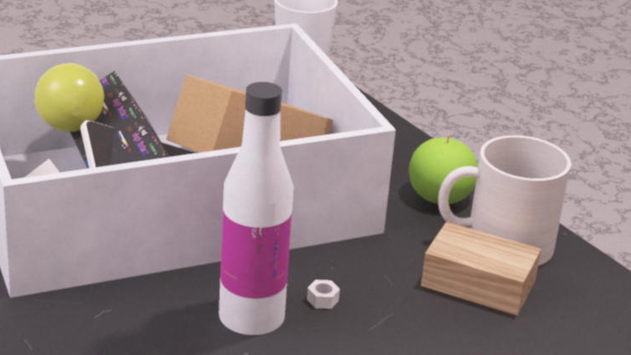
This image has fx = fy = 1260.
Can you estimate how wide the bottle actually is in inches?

~2.3 in.

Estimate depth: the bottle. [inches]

~42 in.

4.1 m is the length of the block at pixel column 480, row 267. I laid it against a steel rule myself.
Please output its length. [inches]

I think there's been a mix-up: it looks like 4.1 in, not 4.1 m.

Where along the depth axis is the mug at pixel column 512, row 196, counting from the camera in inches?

~47.3 in.

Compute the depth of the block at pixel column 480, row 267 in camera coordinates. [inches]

~46.1 in.

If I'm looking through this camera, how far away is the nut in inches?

~45.8 in.

